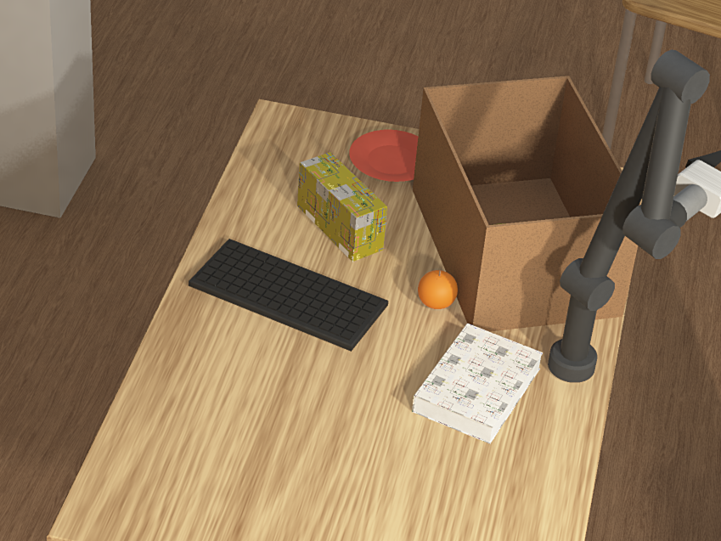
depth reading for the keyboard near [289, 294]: 2.9 metres
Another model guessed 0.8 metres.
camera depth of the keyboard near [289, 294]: 2.9 metres
